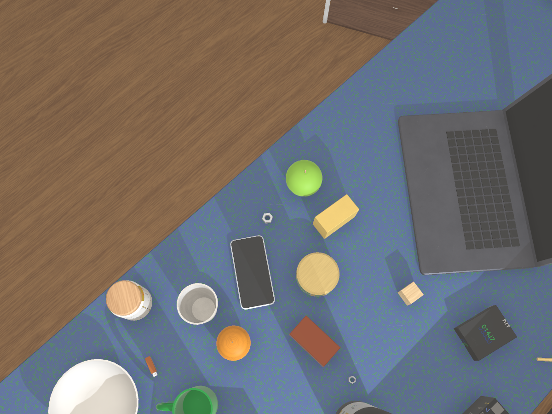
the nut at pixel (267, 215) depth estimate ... 1107 millimeters
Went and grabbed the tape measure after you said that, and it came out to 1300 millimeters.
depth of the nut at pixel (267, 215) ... 1300 millimeters
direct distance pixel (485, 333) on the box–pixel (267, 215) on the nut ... 571 millimeters
